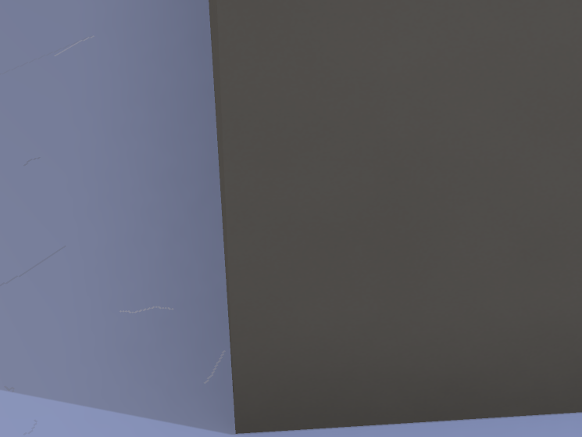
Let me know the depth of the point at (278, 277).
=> 0.311 m
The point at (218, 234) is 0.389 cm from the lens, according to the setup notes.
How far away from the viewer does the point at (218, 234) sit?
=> About 0.389 m, going by the photo. Is 0.389 cm a typo?
